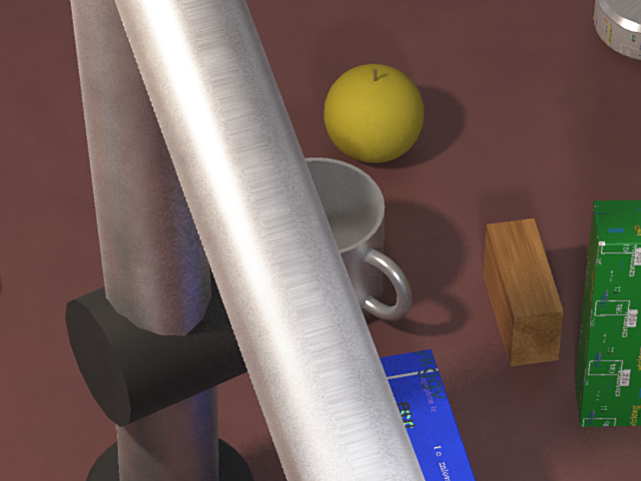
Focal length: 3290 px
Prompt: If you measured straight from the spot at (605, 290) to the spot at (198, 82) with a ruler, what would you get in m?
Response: 0.51

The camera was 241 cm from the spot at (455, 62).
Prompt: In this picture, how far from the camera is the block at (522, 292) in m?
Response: 2.19

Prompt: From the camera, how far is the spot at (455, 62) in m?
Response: 2.41

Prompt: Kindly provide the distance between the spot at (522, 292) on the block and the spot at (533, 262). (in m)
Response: 0.03

